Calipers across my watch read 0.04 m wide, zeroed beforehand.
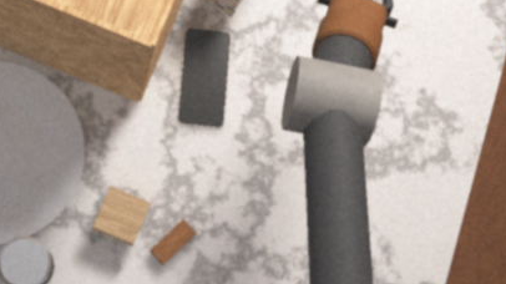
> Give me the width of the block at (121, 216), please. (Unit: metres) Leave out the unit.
0.06
